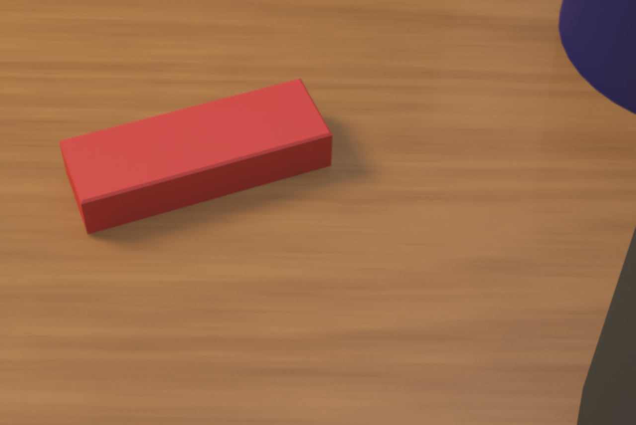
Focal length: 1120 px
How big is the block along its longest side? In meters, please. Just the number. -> 0.084
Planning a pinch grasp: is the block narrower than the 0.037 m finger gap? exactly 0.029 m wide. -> yes
